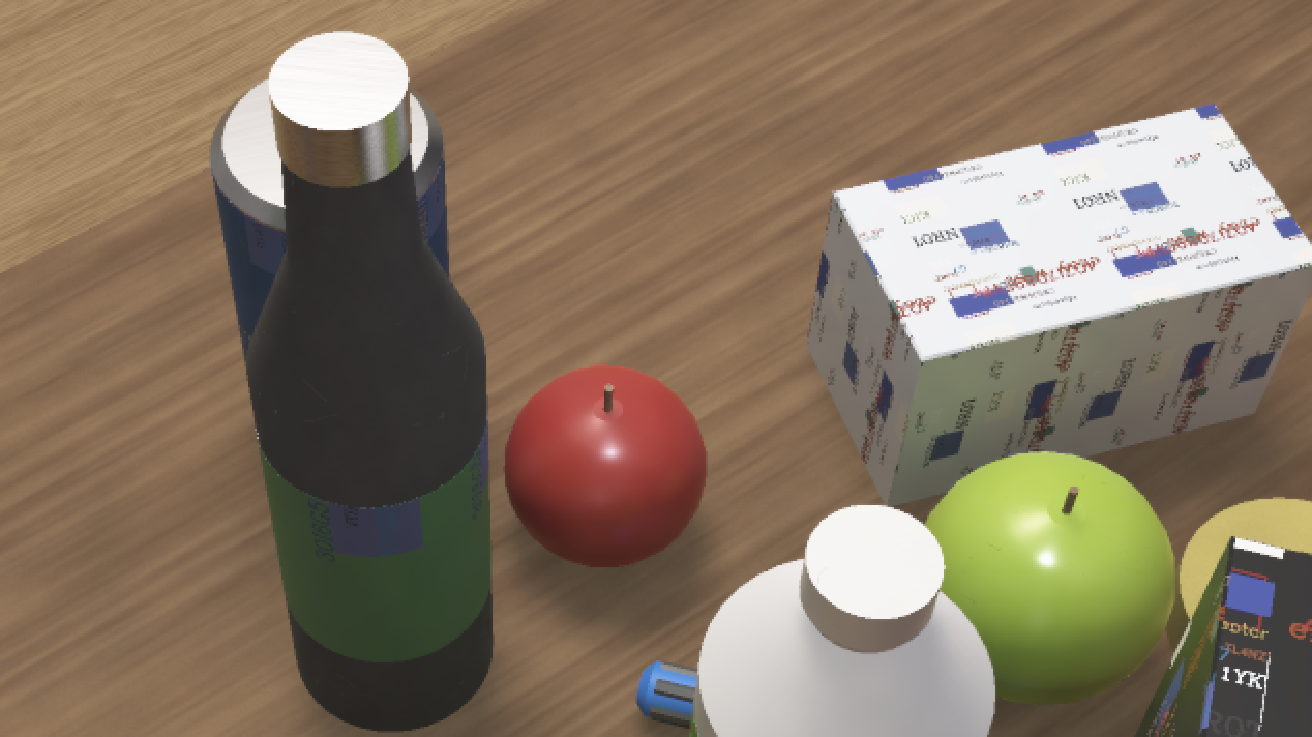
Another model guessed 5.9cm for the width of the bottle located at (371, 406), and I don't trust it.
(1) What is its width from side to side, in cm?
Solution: 5.8cm.
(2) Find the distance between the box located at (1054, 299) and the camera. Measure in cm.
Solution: 62.1cm.
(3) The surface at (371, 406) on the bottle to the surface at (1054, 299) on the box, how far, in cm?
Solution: 22.8cm.
